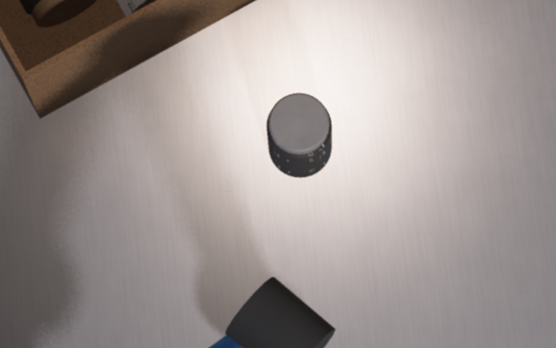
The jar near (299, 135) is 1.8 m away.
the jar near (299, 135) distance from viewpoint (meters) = 1.8
